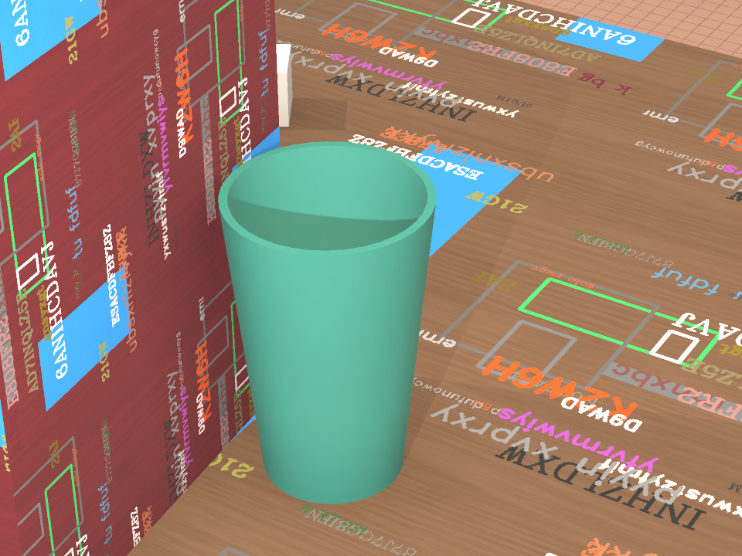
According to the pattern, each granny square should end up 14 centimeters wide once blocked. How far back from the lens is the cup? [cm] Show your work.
Real size: about 12.6 cm
Edges: (317, 142), (378, 492)
Size in pixels = sqrt((378 - 317)^2 + (492 - 142)^2) = 355 px
Focal length: about 1970 px
Distance = focal length * real size / size in pixels = 1970 * 12.6 / 355 = 69.9 cm
